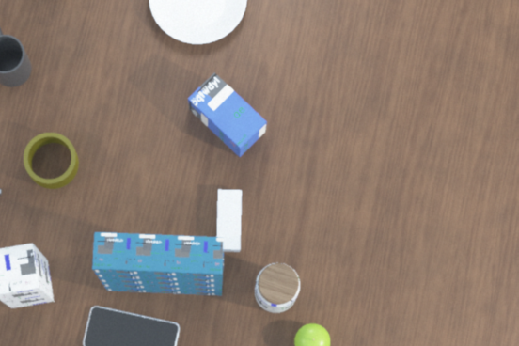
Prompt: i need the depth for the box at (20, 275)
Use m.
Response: 2.21m from the camera.

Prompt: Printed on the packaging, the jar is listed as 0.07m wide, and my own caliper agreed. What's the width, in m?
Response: 0.07m

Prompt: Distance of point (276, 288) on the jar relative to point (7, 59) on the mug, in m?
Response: It comes to 0.62m.

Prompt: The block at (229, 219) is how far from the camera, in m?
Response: That's 2.28m.

